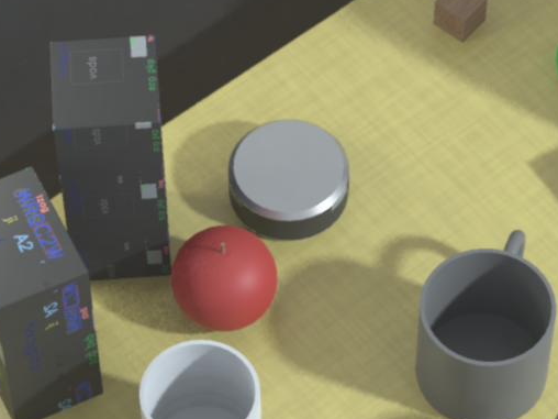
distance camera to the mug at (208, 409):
191 cm
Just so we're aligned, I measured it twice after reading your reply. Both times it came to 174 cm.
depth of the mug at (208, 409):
174 cm
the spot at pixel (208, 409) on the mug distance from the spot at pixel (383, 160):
22 cm
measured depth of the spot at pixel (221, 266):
173 cm
